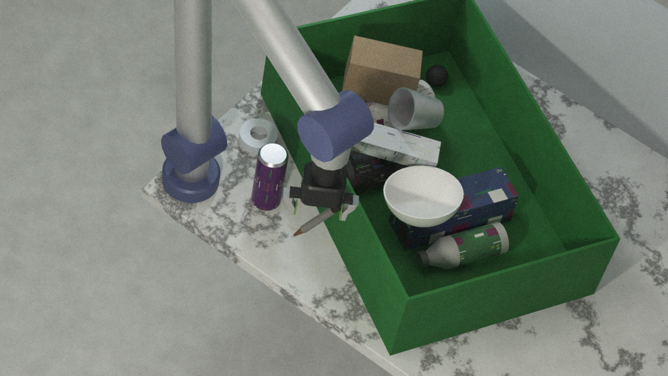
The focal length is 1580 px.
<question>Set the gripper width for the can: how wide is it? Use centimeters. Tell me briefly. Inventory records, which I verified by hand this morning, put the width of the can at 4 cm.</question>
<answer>4 cm</answer>
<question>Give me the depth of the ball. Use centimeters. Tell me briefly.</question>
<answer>That's 234 cm.</answer>
